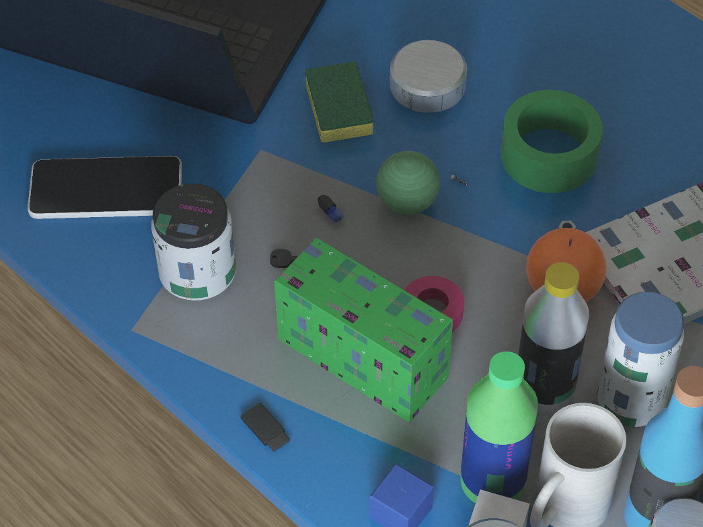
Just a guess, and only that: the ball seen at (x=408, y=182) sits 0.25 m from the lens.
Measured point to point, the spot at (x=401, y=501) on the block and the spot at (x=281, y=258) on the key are 0.33 m apart.
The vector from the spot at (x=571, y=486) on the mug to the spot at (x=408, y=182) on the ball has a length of 0.39 m.
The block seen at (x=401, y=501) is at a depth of 1.56 m.
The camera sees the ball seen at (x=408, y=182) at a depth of 1.76 m.
